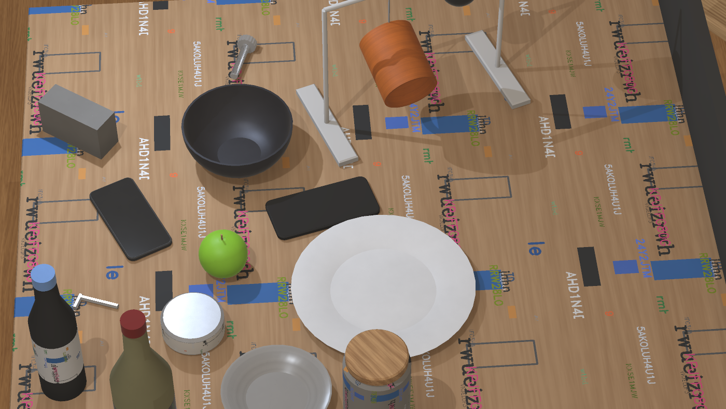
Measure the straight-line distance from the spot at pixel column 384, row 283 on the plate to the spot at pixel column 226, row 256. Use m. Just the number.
0.22

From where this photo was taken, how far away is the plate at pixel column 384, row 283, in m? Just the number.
2.8

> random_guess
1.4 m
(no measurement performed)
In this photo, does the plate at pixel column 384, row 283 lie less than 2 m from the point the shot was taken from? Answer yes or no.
no

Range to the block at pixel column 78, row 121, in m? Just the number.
2.92

